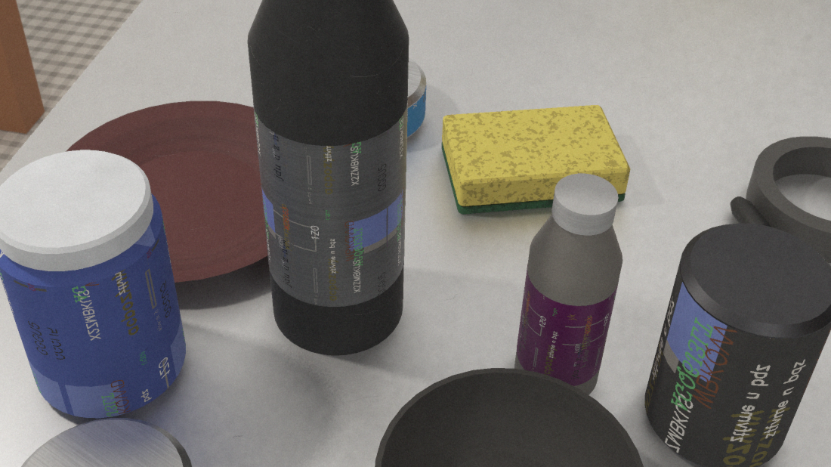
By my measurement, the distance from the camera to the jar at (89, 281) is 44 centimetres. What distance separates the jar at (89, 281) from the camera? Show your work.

Distance = 44.0 cm, as given
No estimate is needed, so the answer is 44.0 cm.
